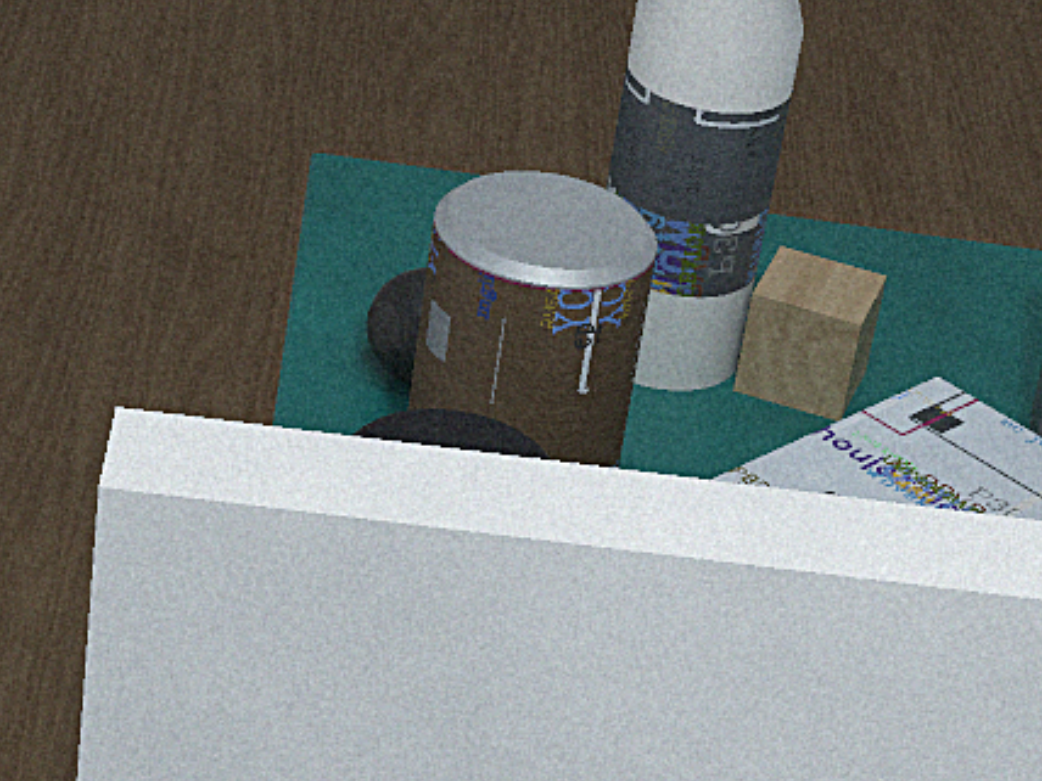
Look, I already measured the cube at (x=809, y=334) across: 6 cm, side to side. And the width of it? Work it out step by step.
Real size ~ 6.0 cm (given)
There's nothing to calculate: the width is 6.0 cm.
